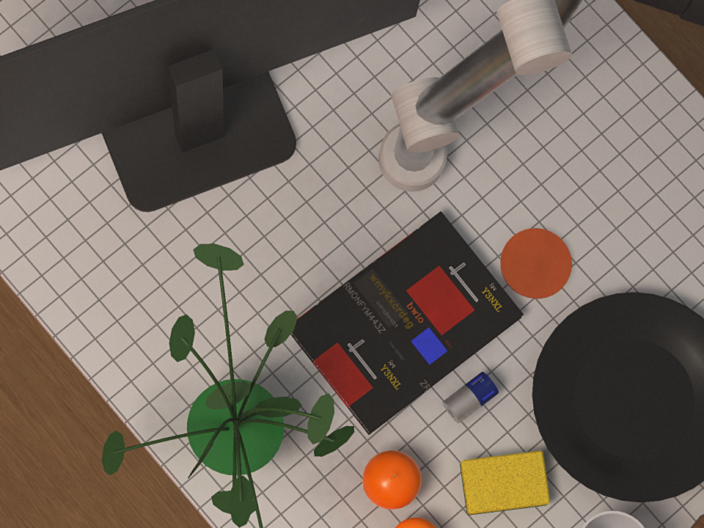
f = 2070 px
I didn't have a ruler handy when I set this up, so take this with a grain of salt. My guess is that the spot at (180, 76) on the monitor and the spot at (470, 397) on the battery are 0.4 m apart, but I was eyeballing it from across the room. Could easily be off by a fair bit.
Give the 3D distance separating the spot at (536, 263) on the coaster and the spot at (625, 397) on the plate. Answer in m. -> Approx. 0.2 m
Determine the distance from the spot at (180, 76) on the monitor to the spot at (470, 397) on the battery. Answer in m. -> Approx. 0.53 m
